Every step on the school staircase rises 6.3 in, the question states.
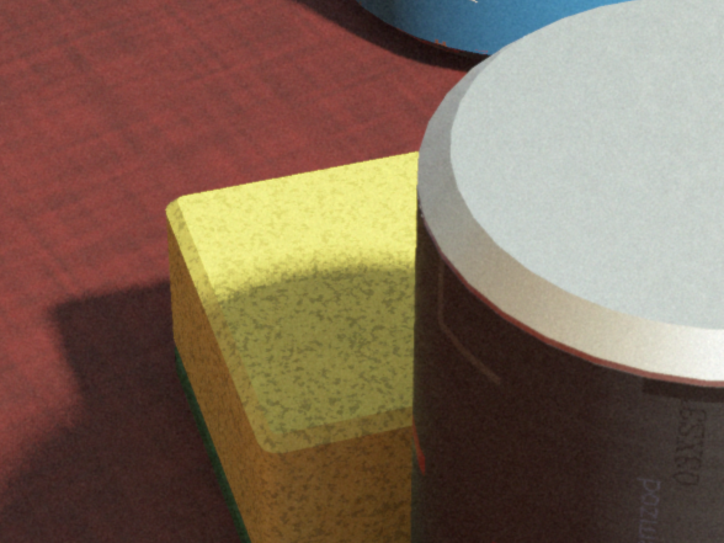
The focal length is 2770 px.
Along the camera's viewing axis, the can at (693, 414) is 12.5 in out.
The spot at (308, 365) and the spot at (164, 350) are 2.5 in apart.
